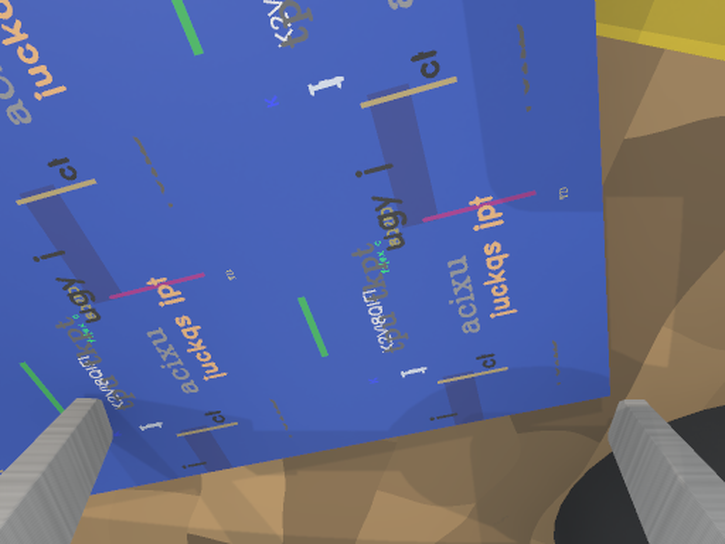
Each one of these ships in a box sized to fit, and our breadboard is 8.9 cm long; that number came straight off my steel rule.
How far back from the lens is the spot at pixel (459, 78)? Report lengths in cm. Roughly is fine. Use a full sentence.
In camera coordinates, the spot at pixel (459, 78) has a depth of 7 cm.
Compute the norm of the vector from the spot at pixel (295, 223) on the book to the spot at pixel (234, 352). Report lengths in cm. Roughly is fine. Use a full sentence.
From the spot at pixel (295, 223) on the book to the spot at pixel (234, 352) it is 3 cm.
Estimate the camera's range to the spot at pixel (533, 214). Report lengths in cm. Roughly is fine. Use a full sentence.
In camera coordinates, the spot at pixel (533, 214) has a depth of 9 cm.
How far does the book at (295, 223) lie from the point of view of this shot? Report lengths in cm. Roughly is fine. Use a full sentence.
The z-distance from the camera to the book at (295, 223) is 9 cm.
